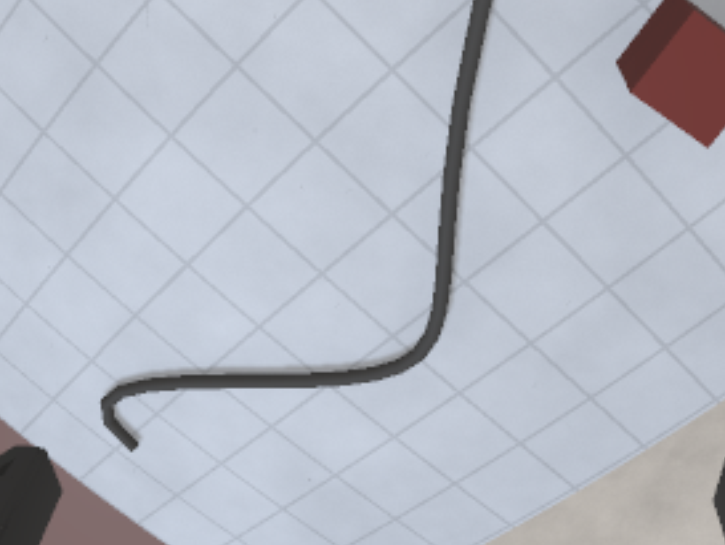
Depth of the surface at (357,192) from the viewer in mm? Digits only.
323

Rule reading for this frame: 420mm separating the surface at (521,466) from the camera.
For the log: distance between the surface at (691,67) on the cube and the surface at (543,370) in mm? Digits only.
172

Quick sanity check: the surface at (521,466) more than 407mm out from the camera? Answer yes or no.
Yes

